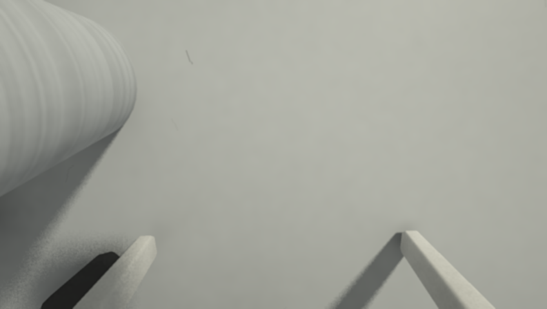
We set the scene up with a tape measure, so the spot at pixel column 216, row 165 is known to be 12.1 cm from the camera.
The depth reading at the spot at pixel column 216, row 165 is 12.1 cm.
